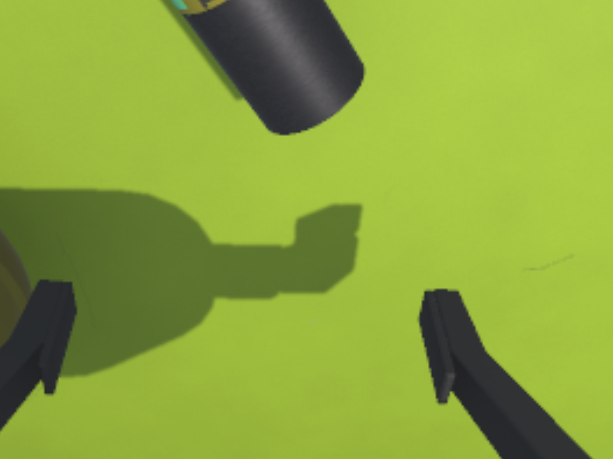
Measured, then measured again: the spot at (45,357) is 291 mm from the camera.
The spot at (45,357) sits 291 mm from the camera.
